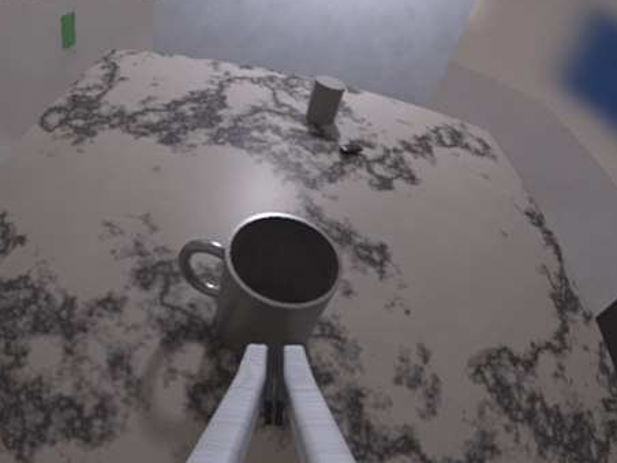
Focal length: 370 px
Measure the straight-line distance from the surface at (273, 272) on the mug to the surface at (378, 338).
11.7 cm

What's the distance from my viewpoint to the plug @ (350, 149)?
53.5 cm

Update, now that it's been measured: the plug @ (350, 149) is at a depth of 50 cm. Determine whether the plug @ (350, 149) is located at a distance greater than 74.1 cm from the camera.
no

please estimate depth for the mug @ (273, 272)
31 cm

